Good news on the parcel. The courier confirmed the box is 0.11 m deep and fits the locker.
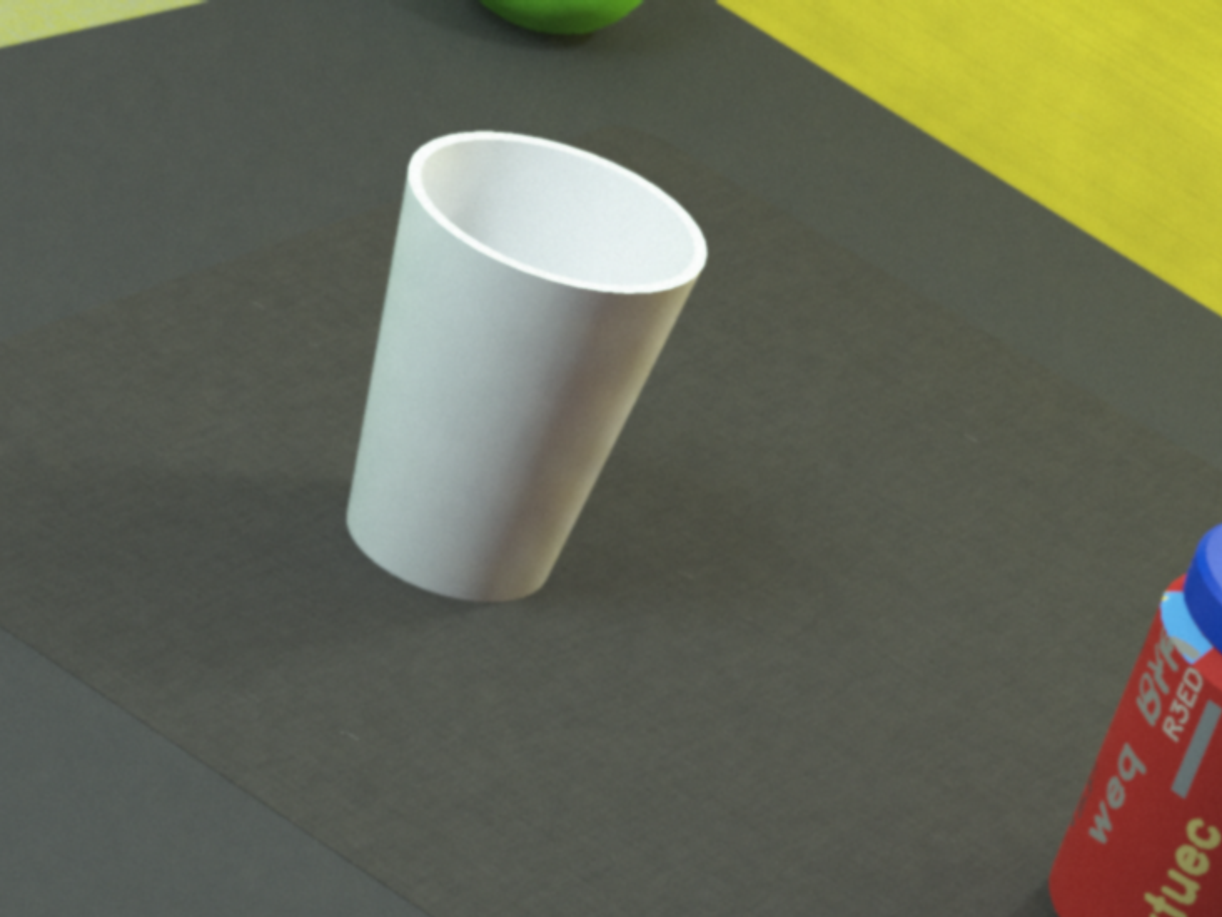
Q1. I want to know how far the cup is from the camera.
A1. 1.51 m

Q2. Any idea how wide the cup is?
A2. 0.07 m

